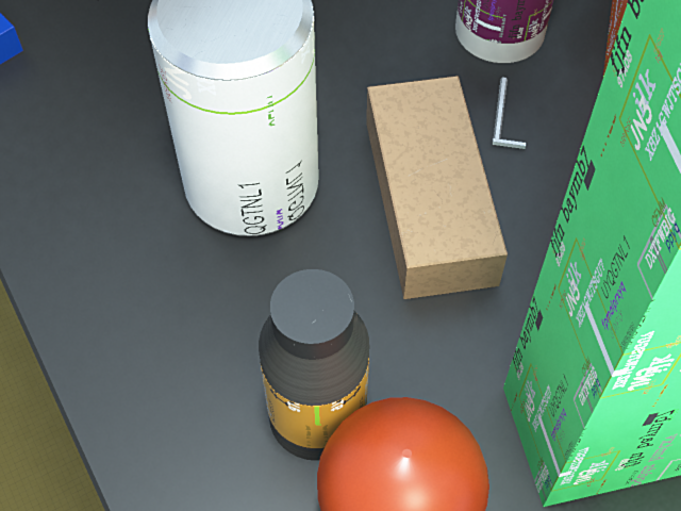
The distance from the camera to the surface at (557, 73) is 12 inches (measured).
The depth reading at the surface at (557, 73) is 12 inches.
